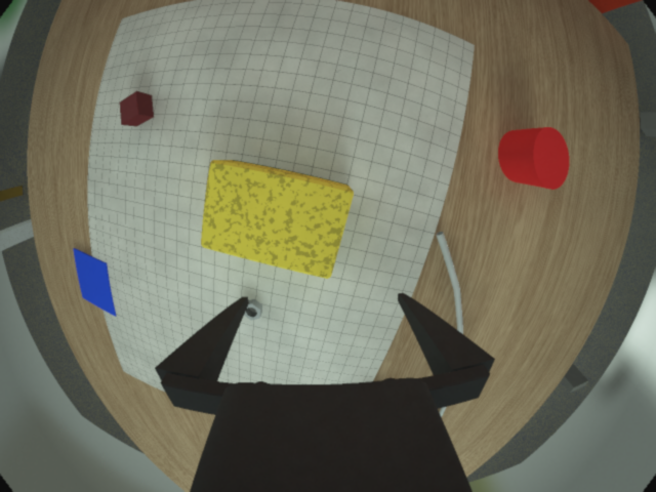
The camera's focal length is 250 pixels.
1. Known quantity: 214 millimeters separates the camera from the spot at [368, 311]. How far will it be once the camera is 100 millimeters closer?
114 millimeters
